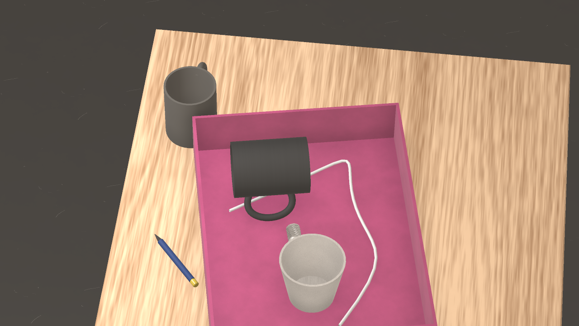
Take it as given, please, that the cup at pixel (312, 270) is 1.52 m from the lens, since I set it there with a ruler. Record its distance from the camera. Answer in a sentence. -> The z-distance from the camera to the cup at pixel (312, 270) is 1.52 m.
